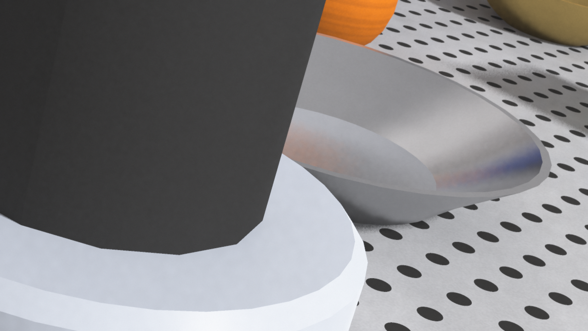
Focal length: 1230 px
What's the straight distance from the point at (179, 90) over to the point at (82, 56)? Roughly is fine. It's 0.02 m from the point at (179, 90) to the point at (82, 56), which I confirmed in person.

0.02 m.

